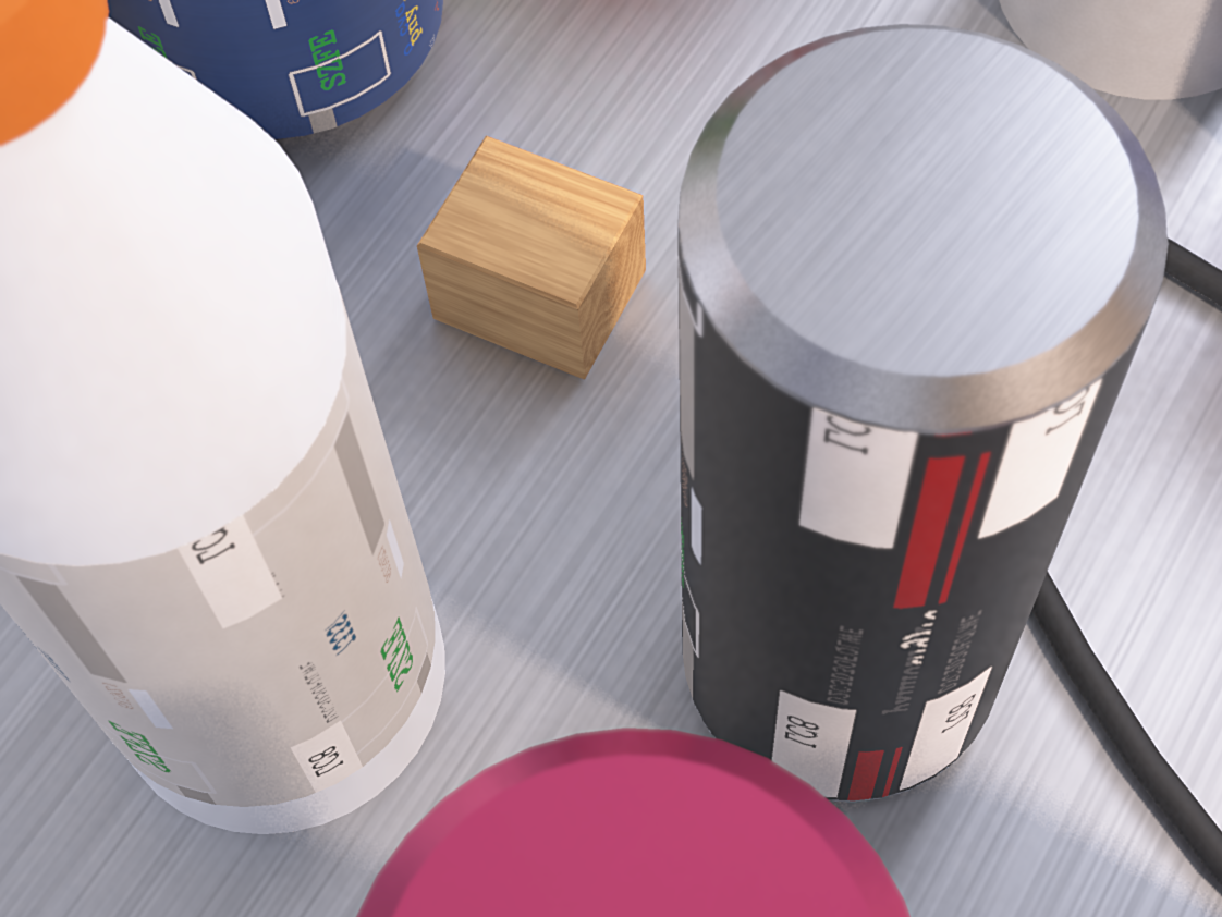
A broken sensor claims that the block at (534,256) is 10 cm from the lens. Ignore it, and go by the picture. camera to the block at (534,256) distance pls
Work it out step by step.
Physical size ≈ 3.9 cm
Endpoints: (436, 215), (632, 294)
Apparent size = √((632 - 436)² + (294 - 215)²) = 211 px
Focal length ≈ 1920 px
Distance = focal length × physical size / apparent size = 1920 × 3.9 / 211 = 35.5 cm
